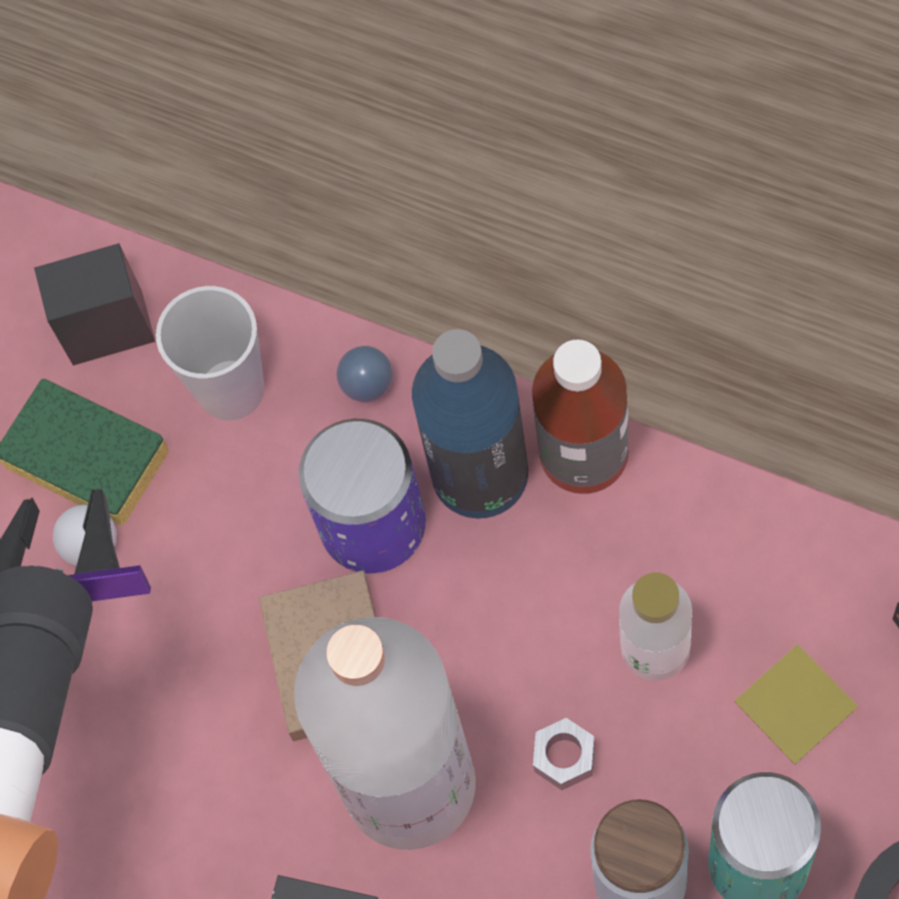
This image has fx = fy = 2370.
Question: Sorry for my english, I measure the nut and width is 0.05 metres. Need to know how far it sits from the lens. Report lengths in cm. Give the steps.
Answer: Actual span = 5.0 cm (given)
Edges: (535, 752), (592, 756)
Span in pixels = √((592 - 535)² + (756 - 752)²) = 57 px
Distance from the camera = focal length × actual span / span in pixels = 2370 × 5.0 / 57 = 207.9 cm
